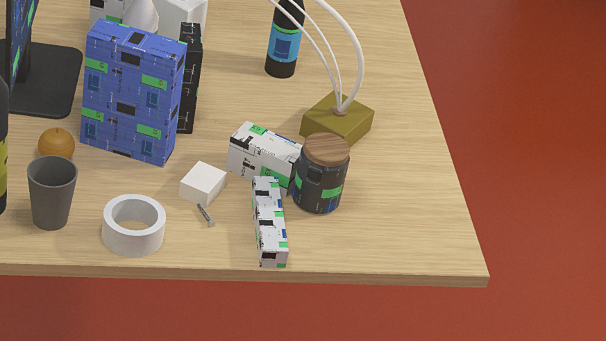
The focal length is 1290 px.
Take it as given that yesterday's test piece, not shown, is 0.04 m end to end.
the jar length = 0.14 m
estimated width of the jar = 0.08 m
